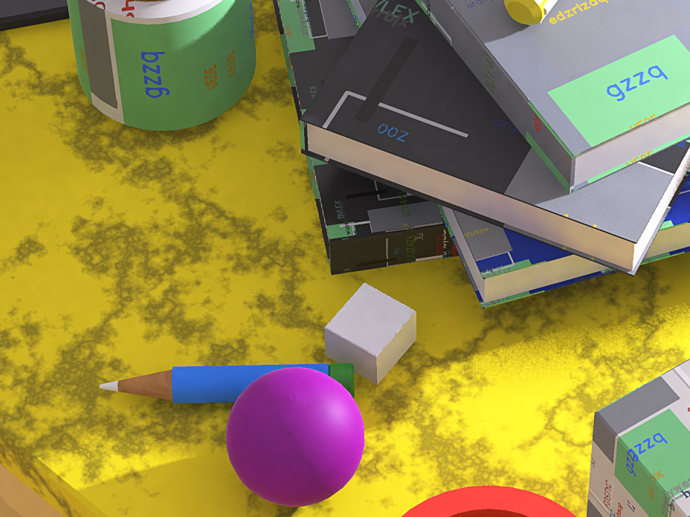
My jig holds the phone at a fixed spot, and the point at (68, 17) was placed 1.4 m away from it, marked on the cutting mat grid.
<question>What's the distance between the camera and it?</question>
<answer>1.4 m</answer>
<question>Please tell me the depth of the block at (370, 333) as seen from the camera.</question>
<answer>about 1.258 m</answer>
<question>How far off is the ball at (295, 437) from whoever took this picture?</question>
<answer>about 1.188 m</answer>
